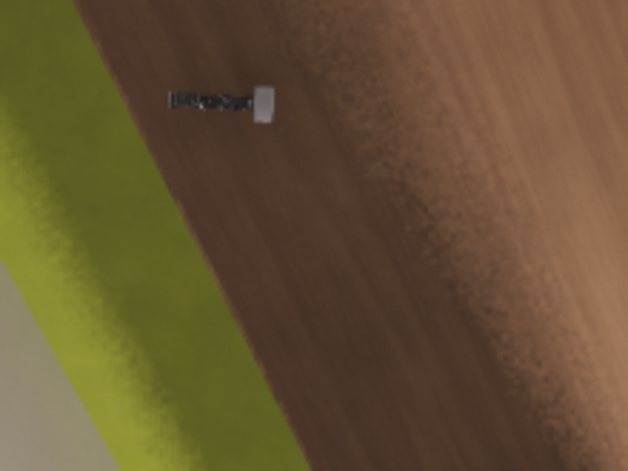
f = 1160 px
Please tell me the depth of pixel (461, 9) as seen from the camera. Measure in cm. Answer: 37.7 centimeters
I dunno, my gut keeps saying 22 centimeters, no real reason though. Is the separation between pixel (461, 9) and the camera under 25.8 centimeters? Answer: no
